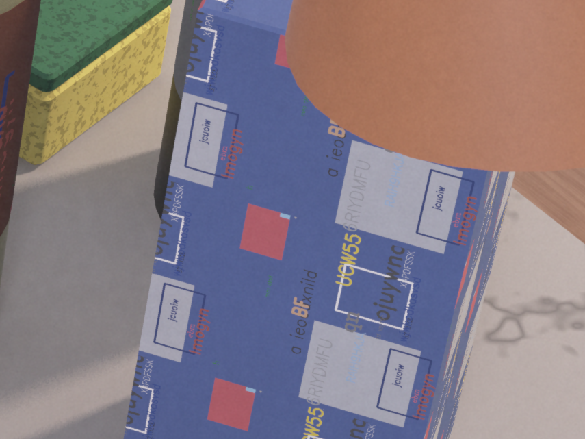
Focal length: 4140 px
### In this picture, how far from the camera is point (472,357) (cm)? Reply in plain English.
Its depth is about 104 cm.

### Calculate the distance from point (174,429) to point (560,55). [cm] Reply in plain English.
Straight line: 25.5 cm.

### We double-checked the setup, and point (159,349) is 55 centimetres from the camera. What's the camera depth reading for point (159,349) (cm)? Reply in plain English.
That's 55 cm.

